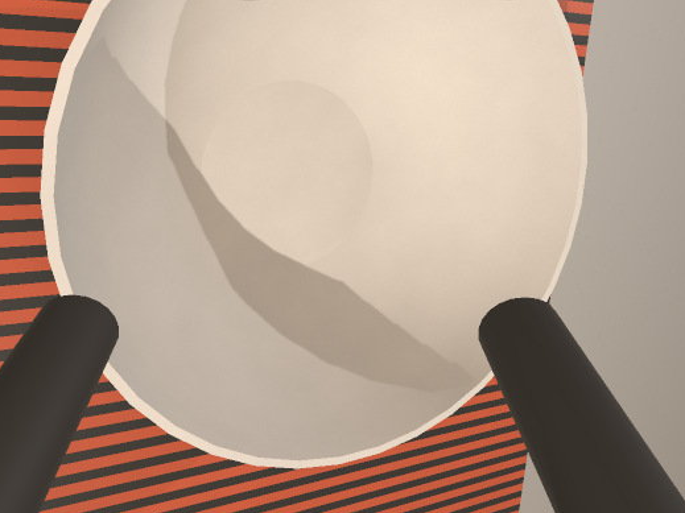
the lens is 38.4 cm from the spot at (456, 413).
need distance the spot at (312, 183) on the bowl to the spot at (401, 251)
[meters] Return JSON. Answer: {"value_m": 0.062}
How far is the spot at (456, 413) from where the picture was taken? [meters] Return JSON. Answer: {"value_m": 0.384}
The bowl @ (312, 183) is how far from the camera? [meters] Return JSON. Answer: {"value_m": 0.29}
